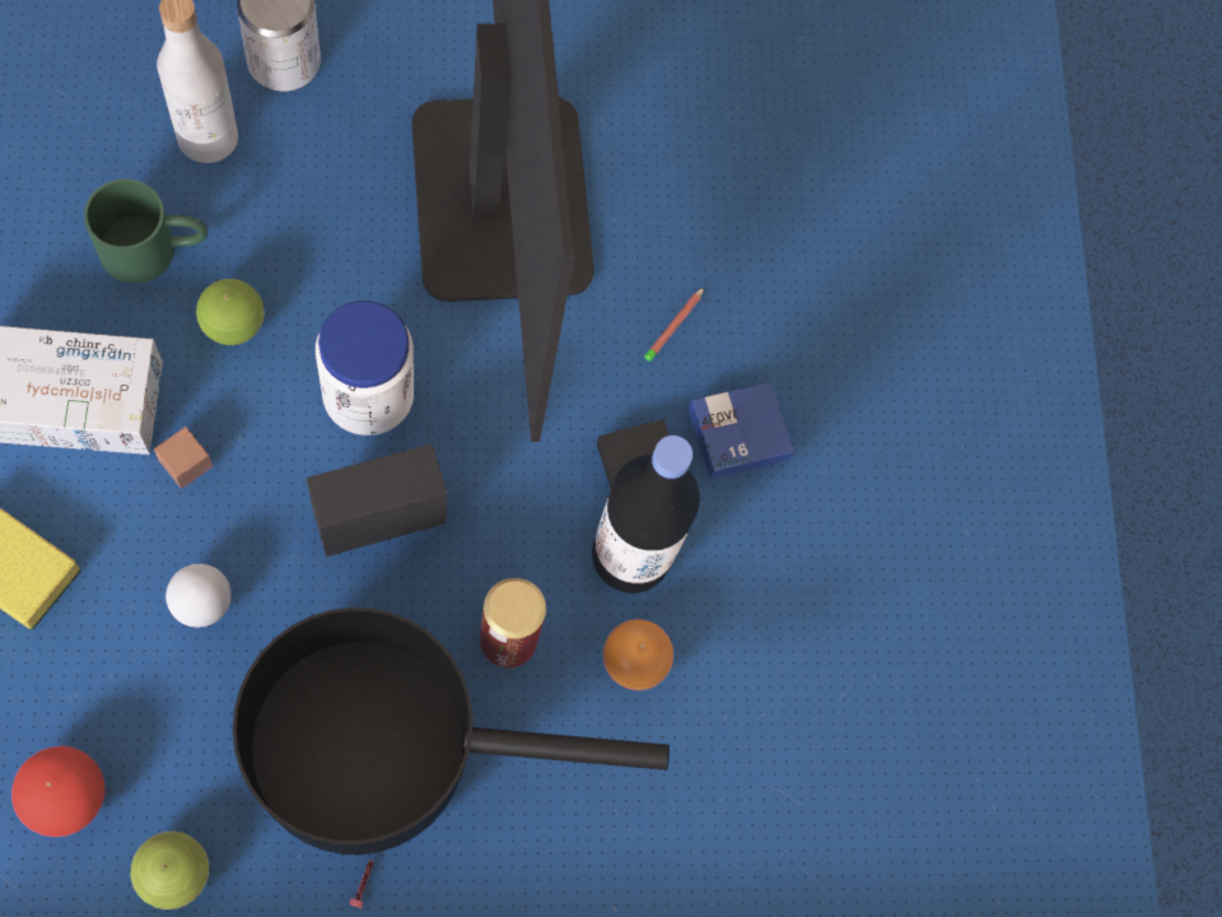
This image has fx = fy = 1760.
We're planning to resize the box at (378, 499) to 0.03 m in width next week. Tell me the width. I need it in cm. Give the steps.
Distance from the camera ≈ 155.8 cm
Edge pixels: (314, 517), (443, 482)
Apparent size = √((443 - 314)² + (517 - 482)²) = 134 px
Real size = distance from the camera × apparent size / focal length = 155.8 × 134 / 1760 = 11.9 cm
